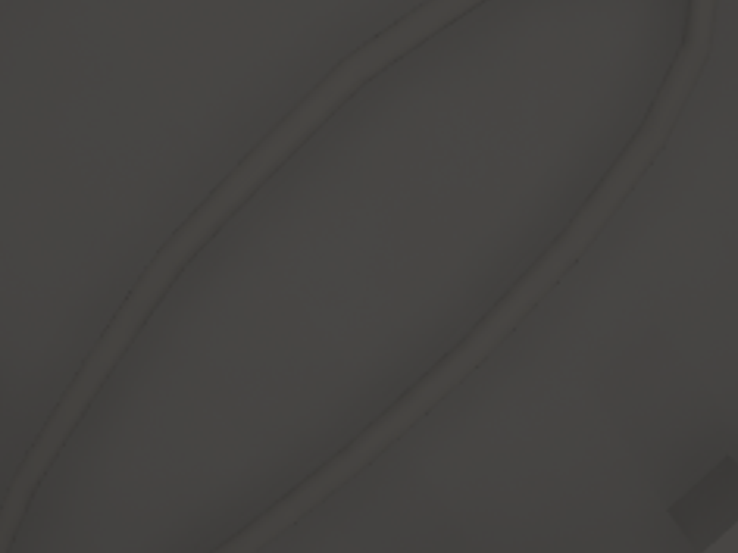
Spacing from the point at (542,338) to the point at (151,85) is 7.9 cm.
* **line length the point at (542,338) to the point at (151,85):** 7.9 cm
